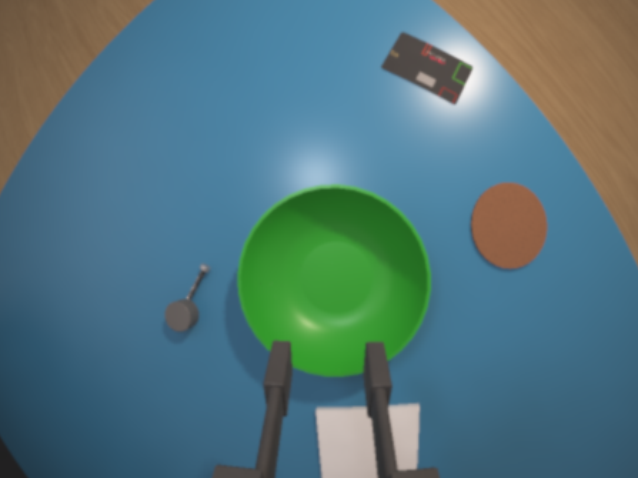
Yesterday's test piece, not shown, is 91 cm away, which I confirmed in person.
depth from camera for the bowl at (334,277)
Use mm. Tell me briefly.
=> Roughly 329mm.
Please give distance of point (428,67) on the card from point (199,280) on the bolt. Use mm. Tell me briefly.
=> Approximately 323mm.
